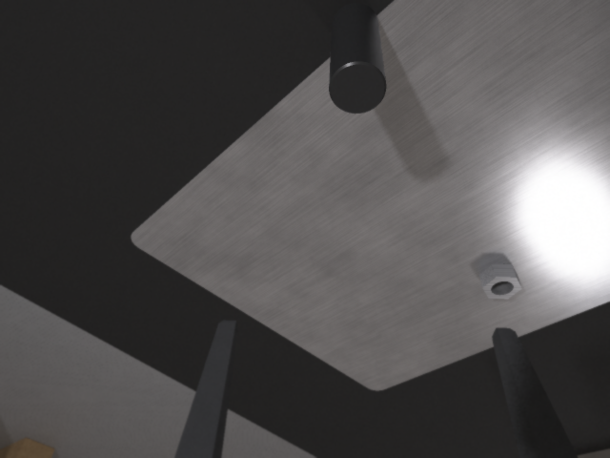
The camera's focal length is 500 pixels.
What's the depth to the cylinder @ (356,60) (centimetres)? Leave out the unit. 25.9
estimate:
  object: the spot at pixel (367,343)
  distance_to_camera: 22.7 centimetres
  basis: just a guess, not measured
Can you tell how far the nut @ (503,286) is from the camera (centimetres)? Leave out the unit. 48.9
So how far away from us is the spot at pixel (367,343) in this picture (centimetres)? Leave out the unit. 58.4
